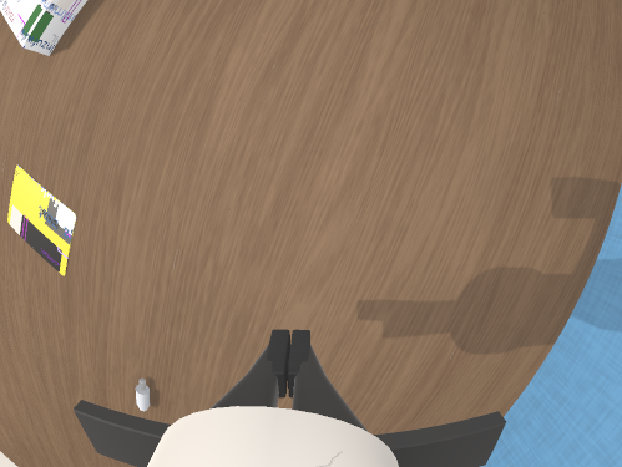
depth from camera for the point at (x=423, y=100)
The depth at the point at (x=423, y=100) is 6 in.
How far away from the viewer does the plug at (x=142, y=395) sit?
The plug at (x=142, y=395) has a depth from the camera of 7 in.
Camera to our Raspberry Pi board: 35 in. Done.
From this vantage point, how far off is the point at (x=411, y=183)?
The z-distance from the camera to the point at (x=411, y=183) is 6 in.
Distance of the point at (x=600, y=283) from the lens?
The camera is separated from the point at (x=600, y=283) by 8 in.
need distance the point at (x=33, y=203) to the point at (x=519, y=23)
Straight-line distance, the point at (x=33, y=203) to the point at (x=519, y=23): 15 in.
